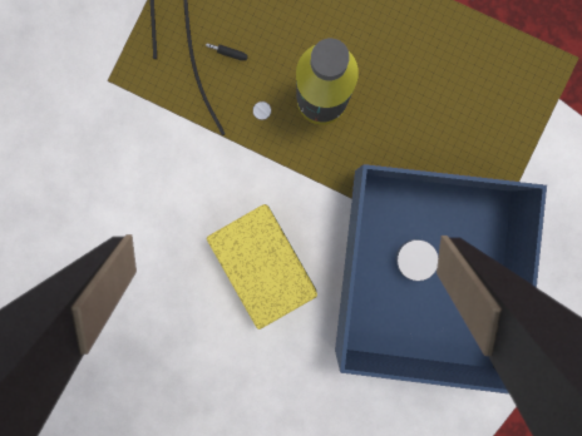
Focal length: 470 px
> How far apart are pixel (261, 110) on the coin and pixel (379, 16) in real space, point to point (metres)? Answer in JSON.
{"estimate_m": 0.163}
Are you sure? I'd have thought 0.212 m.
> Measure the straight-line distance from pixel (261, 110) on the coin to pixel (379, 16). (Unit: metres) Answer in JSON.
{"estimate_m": 0.163}
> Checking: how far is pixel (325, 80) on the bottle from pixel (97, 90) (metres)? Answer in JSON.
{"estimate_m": 0.276}
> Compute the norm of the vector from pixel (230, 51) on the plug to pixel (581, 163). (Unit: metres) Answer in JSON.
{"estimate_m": 0.392}
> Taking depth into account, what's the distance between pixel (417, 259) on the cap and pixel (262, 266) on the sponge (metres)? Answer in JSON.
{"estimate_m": 0.158}
